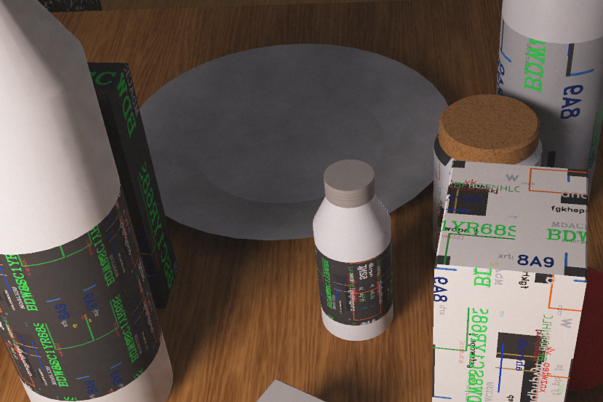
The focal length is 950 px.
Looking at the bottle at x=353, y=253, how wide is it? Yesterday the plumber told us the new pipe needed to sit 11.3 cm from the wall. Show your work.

Distance ≈ 58.5 cm
Edge pixels: (315, 251), (391, 248)
Size in the image = √((391 − 315)² + (251 − 248)²) = 76 px
Physical size = distance × size in the image / focal length = 58.5 × 76 / 950 = 4.7 cm
